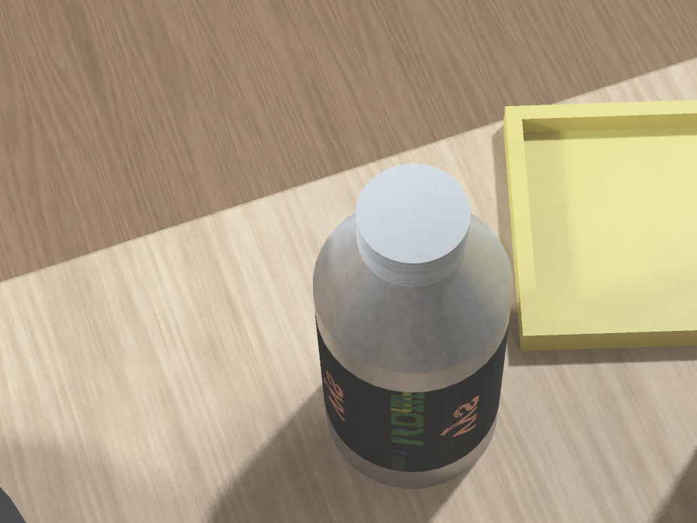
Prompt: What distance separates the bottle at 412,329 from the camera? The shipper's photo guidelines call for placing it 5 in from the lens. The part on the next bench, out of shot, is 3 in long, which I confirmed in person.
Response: 18 in

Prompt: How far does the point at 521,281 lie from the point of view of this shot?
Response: 22 in

